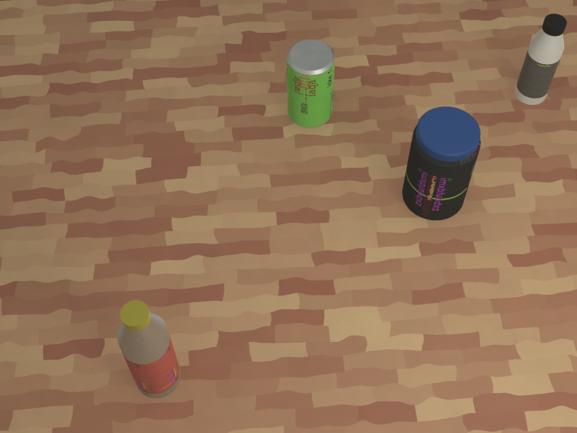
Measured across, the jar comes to 0.081 metres.
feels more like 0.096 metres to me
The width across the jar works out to 0.081 metres.
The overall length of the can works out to 0.13 metres.
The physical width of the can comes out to 0.063 metres.
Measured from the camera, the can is 1.126 metres away.
